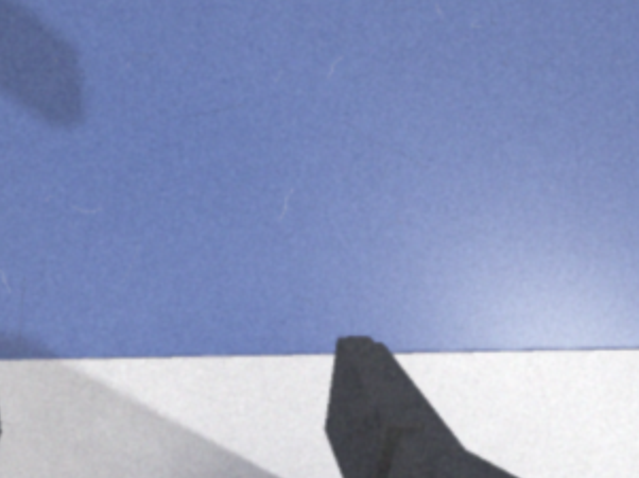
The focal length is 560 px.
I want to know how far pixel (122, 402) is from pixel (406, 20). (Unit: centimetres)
15.3 cm
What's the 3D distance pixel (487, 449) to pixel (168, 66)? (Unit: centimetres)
17.2 cm
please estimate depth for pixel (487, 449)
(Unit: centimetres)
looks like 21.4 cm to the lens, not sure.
22 cm
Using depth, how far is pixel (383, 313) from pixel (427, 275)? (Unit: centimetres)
1.9 cm
